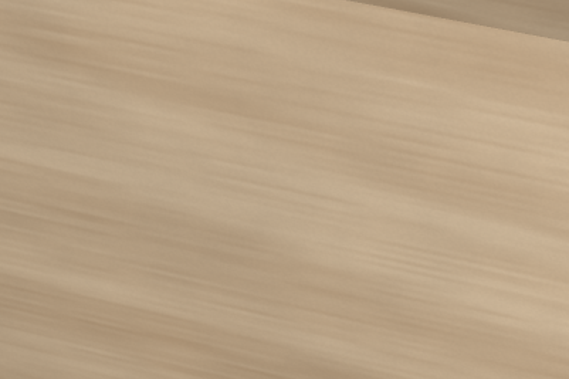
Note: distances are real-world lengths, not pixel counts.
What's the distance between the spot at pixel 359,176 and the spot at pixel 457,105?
The distance is about 0.038 meters.
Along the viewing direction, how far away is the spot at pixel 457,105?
About 0.513 meters.
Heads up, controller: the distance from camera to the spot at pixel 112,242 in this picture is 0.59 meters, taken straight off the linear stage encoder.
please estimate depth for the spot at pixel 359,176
That's 0.542 meters.
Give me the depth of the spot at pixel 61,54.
That's 0.552 meters.
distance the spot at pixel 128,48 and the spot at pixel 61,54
0.019 meters
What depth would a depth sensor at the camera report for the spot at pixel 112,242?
From what you told me, 0.59 meters.
